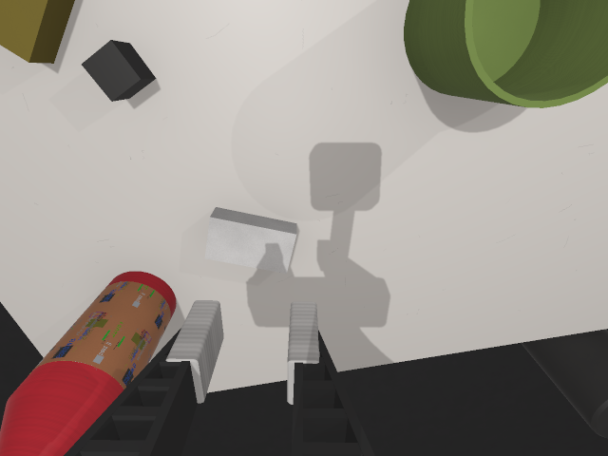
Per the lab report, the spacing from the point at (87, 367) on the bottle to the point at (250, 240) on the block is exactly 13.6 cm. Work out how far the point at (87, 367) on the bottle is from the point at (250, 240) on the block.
13.6 cm.
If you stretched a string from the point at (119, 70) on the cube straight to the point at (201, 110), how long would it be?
About 5.6 cm.
